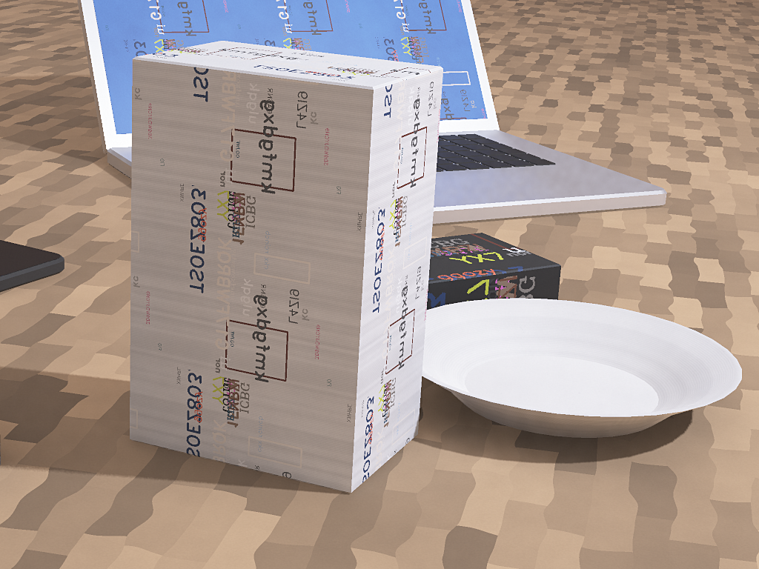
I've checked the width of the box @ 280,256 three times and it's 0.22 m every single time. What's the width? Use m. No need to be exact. 0.22
